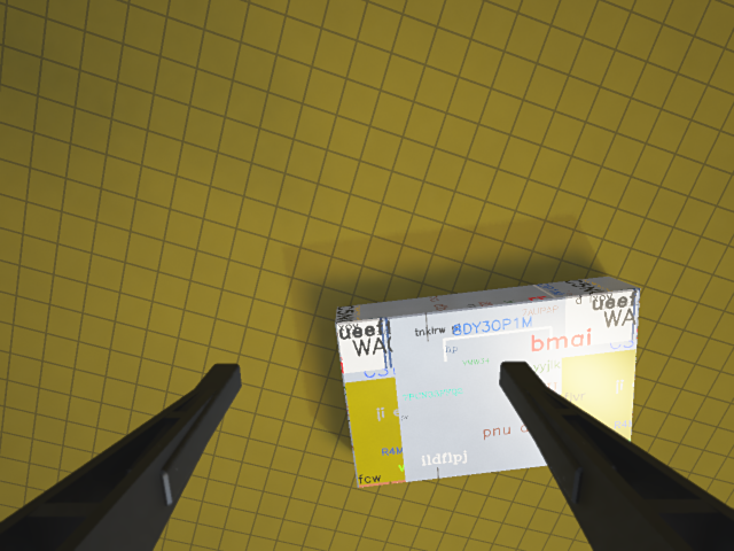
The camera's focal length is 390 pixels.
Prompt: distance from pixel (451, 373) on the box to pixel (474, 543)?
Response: 0.135 m

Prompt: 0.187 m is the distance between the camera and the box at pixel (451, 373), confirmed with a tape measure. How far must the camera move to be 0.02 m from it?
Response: 0.167 m

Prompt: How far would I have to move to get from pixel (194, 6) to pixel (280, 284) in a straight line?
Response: 0.129 m

